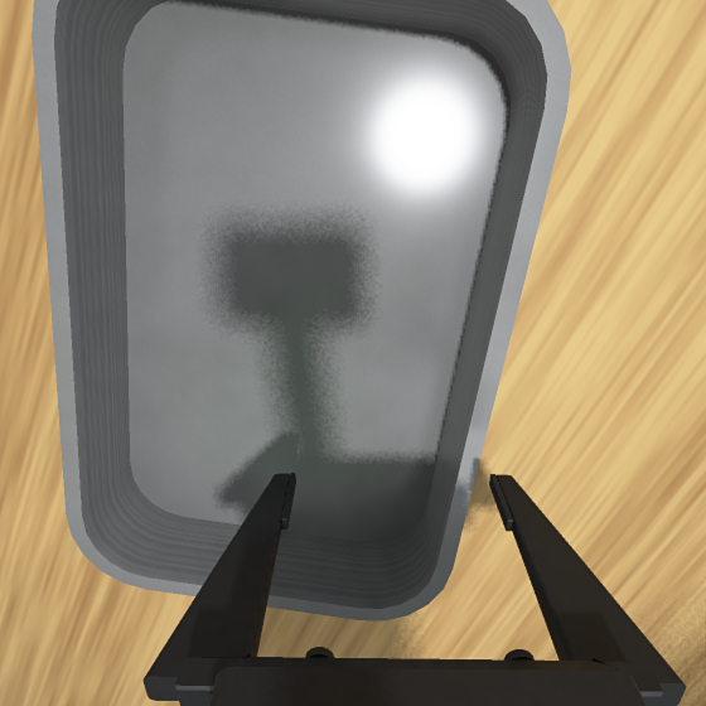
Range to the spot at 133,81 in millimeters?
The camera is separated from the spot at 133,81 by 173 millimetres.
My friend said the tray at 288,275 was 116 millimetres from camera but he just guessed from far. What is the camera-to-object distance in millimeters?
The z-distance from the camera to the tray at 288,275 is 193 millimetres.
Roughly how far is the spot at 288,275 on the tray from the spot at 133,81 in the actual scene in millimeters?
From the spot at 288,275 on the tray to the spot at 133,81 it is 87 millimetres.
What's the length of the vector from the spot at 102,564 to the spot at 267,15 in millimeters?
Going straight from the spot at 102,564 to the spot at 267,15 covers 215 millimetres.
